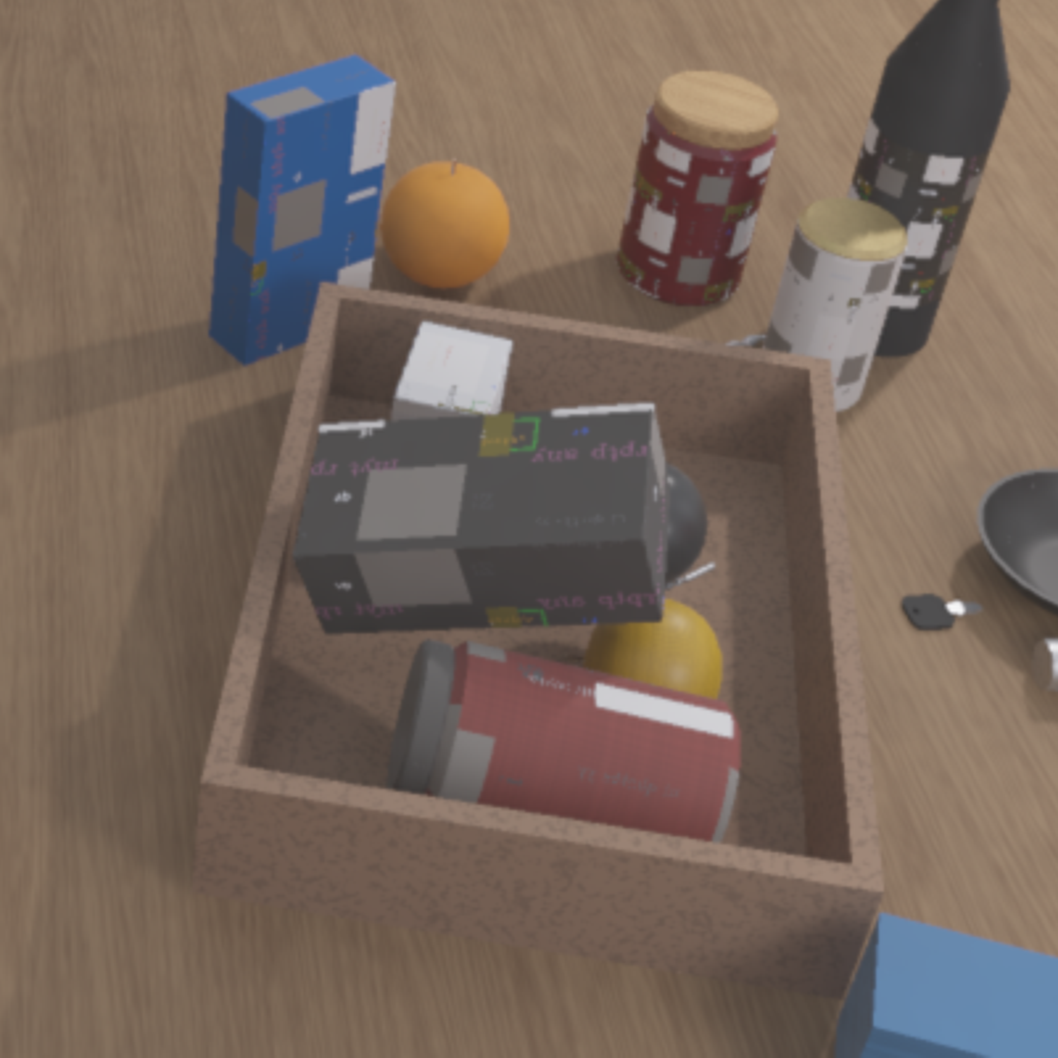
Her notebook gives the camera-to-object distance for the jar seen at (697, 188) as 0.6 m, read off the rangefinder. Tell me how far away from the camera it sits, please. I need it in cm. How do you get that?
Distance from the camera = 60.0 cm, as given
No estimate is needed, so the answer is 60.0 cm.
